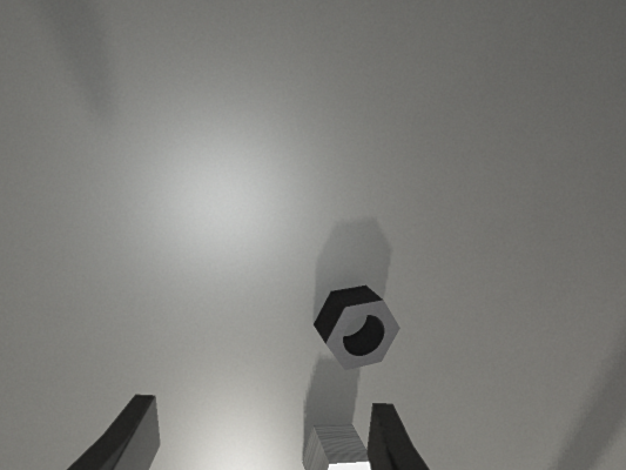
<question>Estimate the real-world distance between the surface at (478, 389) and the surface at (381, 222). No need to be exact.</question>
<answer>About 16 centimetres</answer>
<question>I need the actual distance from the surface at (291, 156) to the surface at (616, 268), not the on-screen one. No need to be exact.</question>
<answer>About 27 centimetres</answer>
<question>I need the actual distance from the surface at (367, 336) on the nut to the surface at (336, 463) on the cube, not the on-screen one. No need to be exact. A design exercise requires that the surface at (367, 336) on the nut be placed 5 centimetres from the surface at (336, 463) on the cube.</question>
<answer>About 7 centimetres</answer>
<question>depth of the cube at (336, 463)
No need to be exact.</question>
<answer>About 19 centimetres</answer>
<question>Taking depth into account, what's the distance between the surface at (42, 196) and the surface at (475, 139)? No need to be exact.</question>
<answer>About 22 centimetres</answer>
